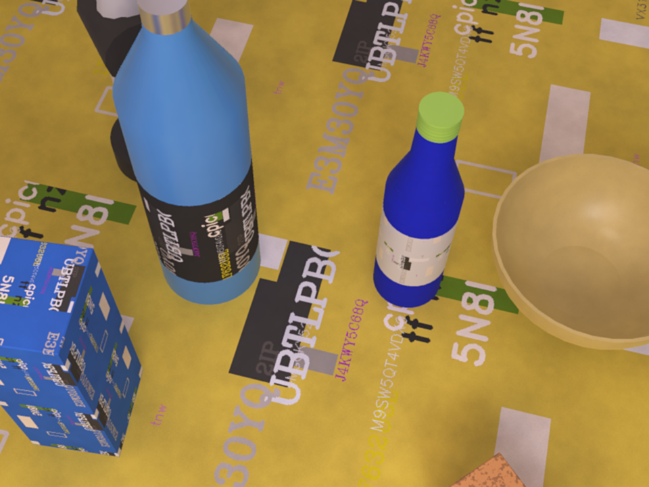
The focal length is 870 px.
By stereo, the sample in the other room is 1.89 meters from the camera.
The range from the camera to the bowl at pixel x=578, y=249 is 0.79 meters.
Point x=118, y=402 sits 0.66 meters from the camera.
